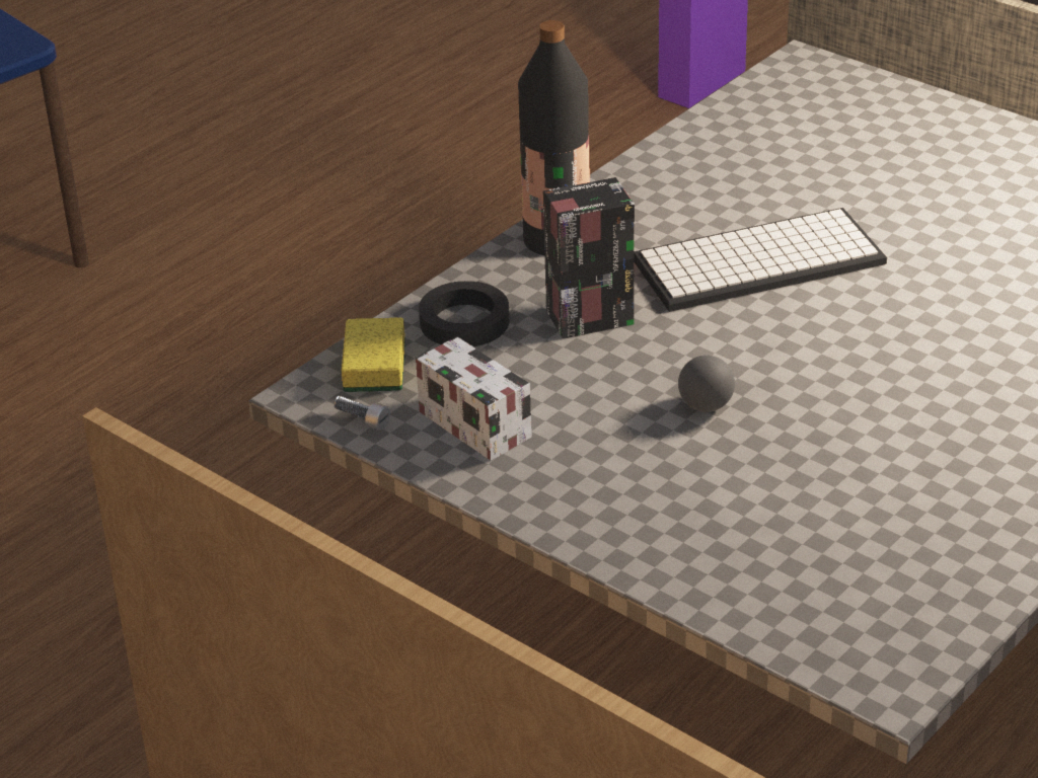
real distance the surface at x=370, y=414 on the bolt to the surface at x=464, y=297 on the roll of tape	0.28 m.
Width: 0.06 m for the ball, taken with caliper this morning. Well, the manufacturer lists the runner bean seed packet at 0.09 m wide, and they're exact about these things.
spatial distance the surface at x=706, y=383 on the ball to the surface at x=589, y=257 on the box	0.21 m.
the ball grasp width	0.06 m.
